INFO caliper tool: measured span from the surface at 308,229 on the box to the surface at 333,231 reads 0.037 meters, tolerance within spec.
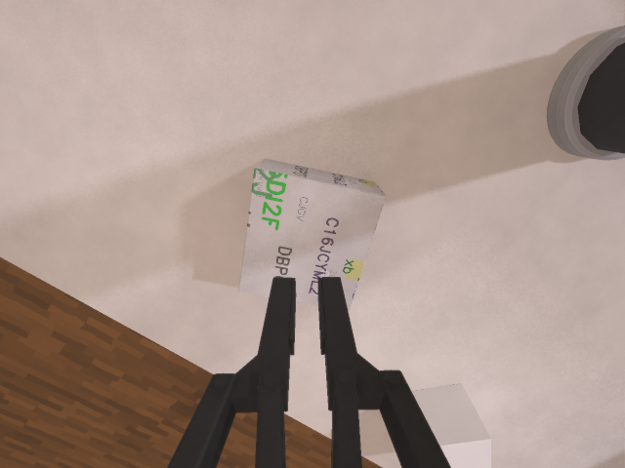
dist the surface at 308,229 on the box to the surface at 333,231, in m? 0.037 meters.
